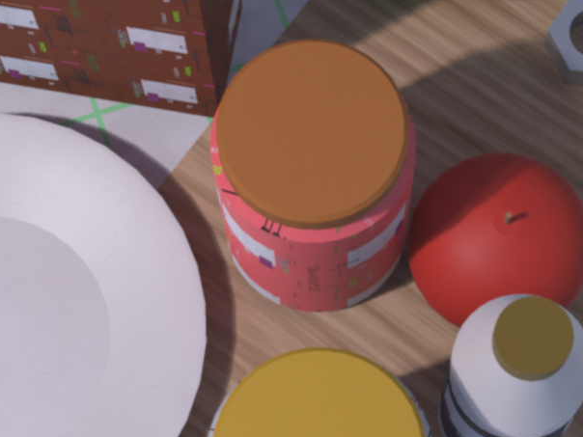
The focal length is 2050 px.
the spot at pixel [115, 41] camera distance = 0.886 m.
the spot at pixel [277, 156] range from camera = 0.805 m.
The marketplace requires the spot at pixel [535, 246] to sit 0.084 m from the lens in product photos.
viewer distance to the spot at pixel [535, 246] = 0.867 m.
